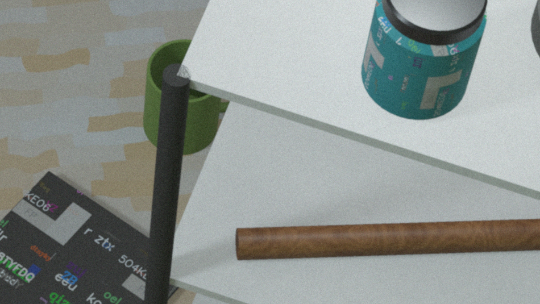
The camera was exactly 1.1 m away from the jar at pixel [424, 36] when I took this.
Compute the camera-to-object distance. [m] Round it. Depth: 1.1 m.
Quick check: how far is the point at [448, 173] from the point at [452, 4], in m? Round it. I get 0.3 m.
